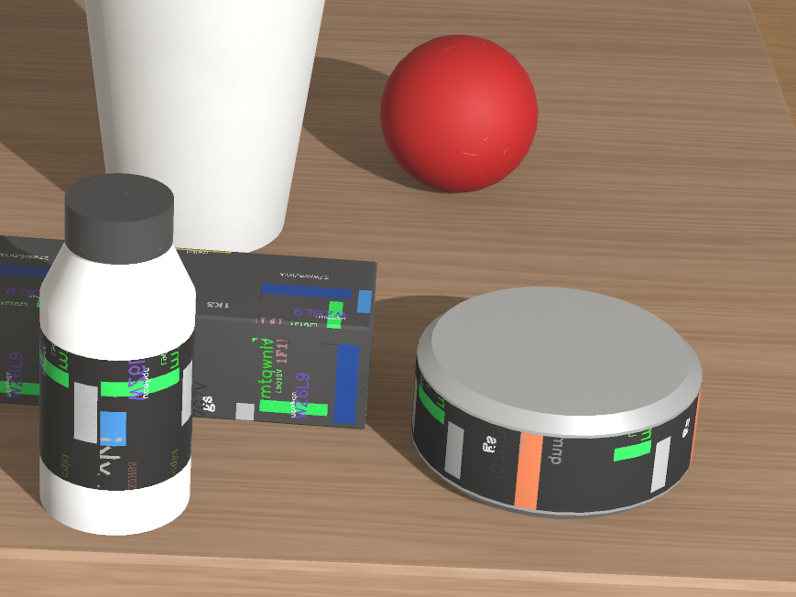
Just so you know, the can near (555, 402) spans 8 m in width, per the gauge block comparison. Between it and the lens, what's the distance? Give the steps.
8 m can't be right, so I'll go by the picture.
True size ≈ 8.3 cm
Edge pixels: (414, 388), (697, 417)
Size in the image = √((697 − 414)² + (417 − 388)²) = 284 px
Focal length ≈ 2630 px
Depth = focal length × true size ÷ size in the image = 2630 × 8.3 ÷ 284 = 76.9 cm
